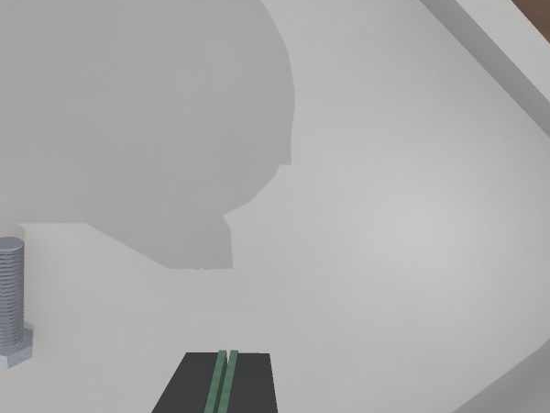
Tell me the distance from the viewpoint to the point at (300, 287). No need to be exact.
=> 13 cm
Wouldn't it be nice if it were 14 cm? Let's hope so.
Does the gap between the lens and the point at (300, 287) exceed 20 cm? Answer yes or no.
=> no
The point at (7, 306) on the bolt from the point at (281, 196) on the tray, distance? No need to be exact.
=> 8 cm
